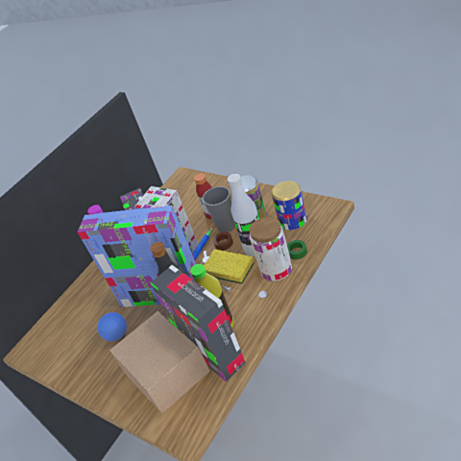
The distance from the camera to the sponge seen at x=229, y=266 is 1.389 m.
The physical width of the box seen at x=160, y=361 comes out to 0.169 m.
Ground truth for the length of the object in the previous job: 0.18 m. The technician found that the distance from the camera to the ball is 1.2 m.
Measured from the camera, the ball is 1.2 m away.
